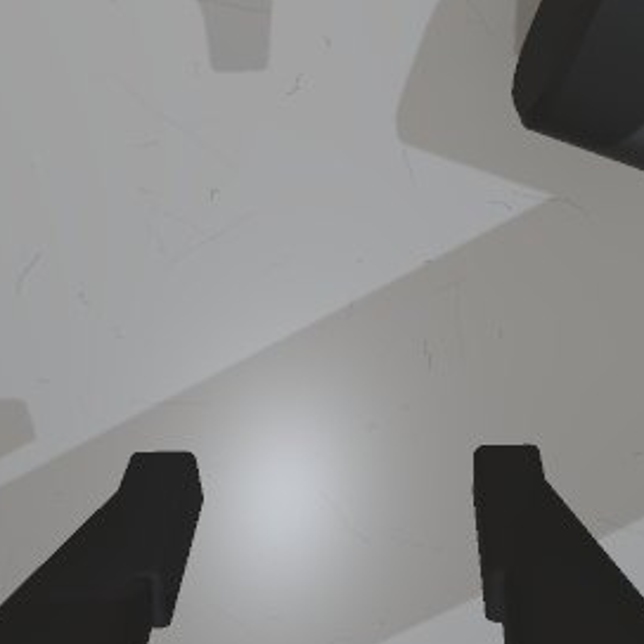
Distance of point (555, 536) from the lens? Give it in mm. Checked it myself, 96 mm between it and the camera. 96 mm.
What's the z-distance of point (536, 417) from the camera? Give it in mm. 167 mm.
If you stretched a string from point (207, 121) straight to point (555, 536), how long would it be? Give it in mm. 83 mm.
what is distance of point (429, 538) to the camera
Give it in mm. 185 mm.
